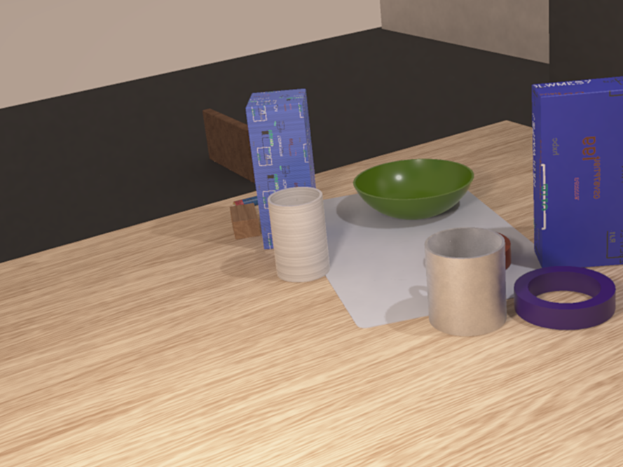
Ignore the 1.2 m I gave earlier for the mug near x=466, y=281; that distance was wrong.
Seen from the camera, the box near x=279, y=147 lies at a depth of 1.21 m.
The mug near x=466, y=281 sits 0.97 m from the camera.
